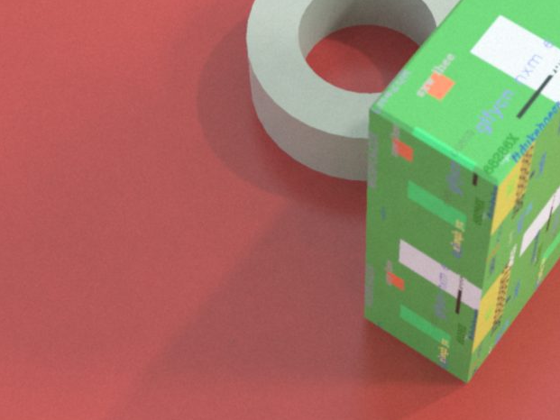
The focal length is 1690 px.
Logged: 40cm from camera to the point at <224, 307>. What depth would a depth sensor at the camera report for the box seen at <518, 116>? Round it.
about 31cm
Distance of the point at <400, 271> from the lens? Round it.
about 36cm
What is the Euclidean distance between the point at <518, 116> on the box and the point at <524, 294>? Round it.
about 8cm
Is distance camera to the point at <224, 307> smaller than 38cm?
no
